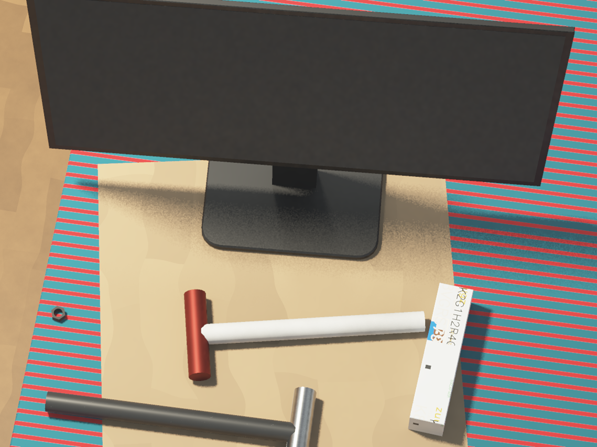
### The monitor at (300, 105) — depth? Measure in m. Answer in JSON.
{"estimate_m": 2.98}

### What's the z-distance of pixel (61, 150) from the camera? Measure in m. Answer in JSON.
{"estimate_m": 4.28}

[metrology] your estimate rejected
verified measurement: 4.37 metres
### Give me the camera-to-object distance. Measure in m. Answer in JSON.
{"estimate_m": 4.37}

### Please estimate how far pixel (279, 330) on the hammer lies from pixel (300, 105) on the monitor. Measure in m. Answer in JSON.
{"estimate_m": 0.3}

